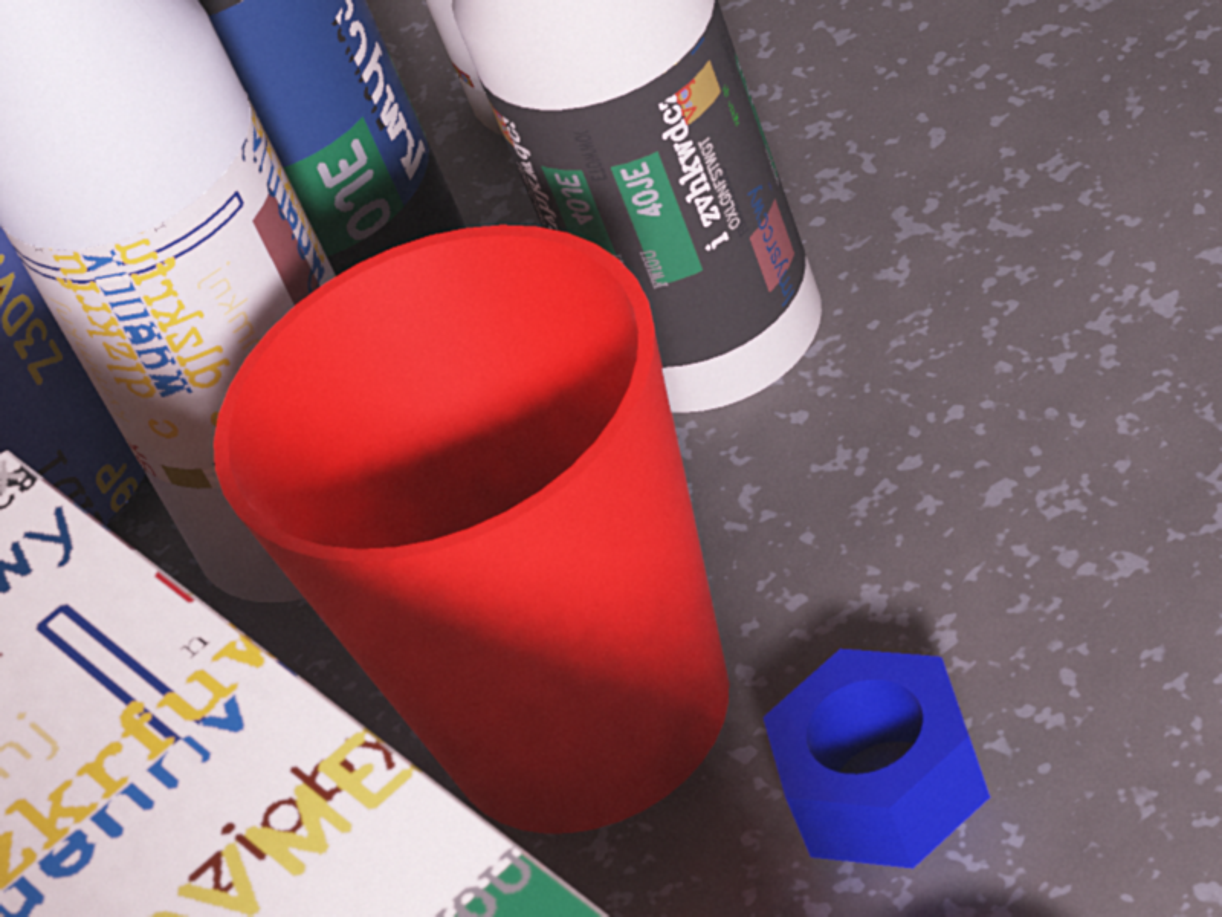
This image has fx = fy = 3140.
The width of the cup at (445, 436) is 8cm.
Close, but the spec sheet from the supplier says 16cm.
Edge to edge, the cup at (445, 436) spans 16cm.
